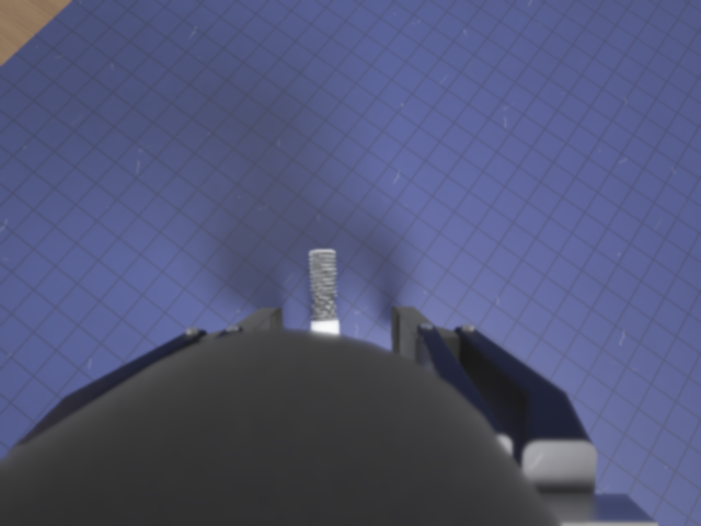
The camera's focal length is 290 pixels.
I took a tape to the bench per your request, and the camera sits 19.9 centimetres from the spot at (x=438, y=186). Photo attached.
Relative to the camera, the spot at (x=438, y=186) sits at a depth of 19.9 centimetres.
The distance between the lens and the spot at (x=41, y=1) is 110.1 centimetres.
